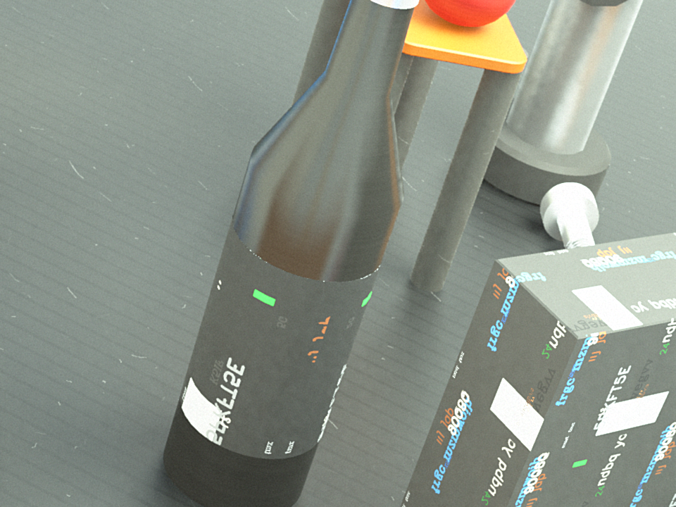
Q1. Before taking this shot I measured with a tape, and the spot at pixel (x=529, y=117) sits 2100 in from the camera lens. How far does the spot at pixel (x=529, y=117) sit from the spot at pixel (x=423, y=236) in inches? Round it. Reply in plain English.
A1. I get 5 in.

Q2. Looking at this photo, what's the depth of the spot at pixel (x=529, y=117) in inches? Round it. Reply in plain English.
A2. I think there's been a mix-up: it looks like 53 in, not 2100 in.

